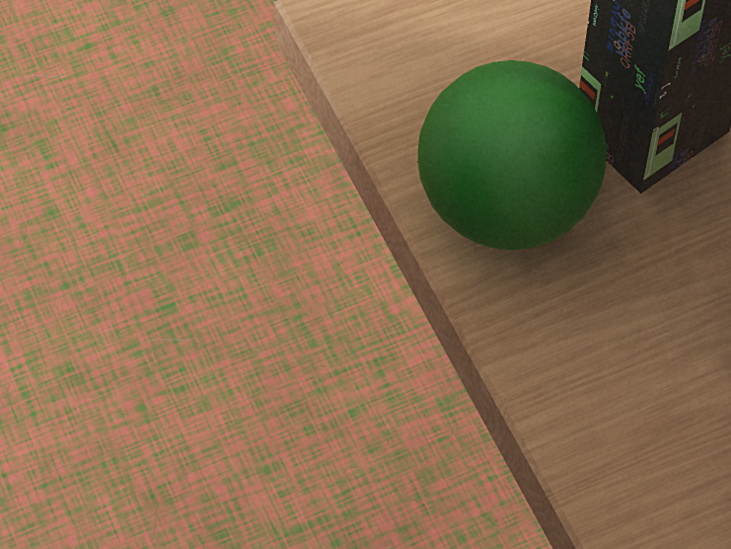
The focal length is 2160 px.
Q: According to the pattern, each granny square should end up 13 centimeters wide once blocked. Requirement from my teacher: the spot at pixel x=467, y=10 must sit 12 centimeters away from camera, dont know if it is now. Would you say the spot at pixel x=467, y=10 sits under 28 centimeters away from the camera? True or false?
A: False
